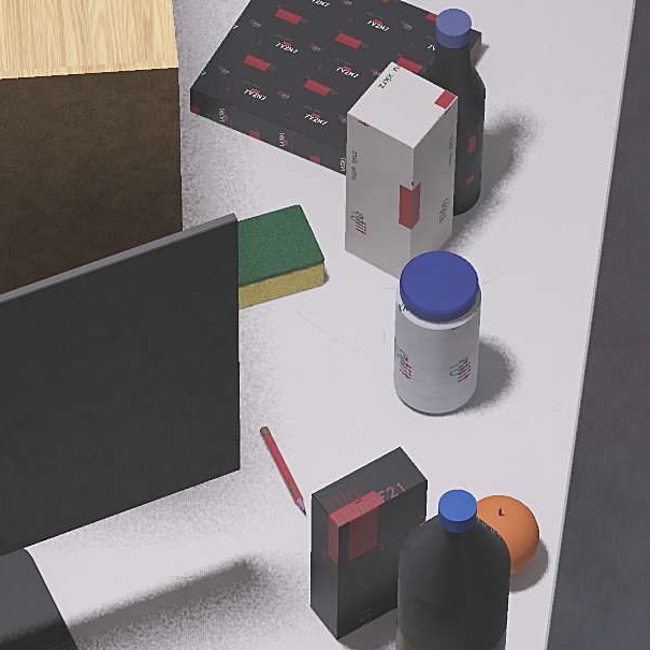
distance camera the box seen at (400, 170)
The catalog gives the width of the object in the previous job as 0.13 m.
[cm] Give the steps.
True span ~ 9.5 cm
Opposite edges: (346, 168), (453, 172)
Apparent span = sqrt((453 - 346)**2 + (172 - 168)**2) = 107 px
Focal length ~ 5230 px
Depth = focal length * true span / apparent span = 5230 * 9.5 / 107 = 464.3 cm
